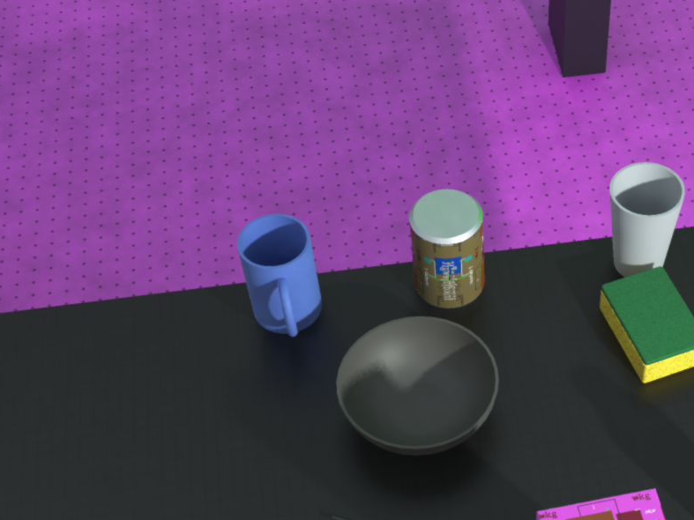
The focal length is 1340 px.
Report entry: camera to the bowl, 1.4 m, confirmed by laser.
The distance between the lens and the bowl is 1.4 m.
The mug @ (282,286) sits 1.36 m from the camera.
